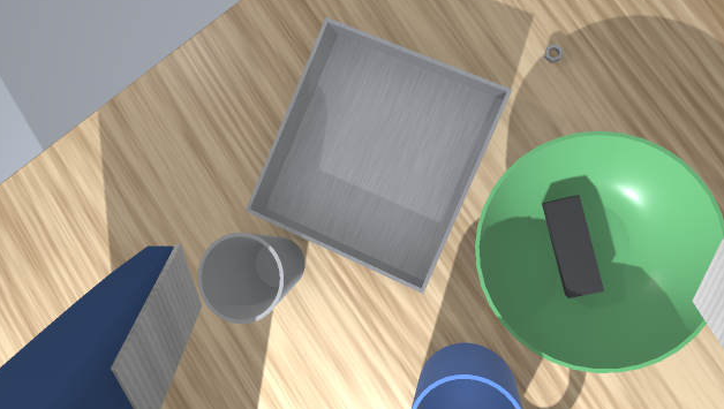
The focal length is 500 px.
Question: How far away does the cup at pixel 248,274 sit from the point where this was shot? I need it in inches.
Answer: 17.7 inches

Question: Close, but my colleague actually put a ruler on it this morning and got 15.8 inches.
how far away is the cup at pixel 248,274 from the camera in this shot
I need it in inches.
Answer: 15.8 inches

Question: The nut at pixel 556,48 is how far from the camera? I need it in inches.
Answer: 14.2 inches

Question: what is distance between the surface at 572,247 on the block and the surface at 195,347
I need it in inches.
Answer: 12.3 inches

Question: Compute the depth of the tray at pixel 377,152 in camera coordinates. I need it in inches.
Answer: 15.4 inches

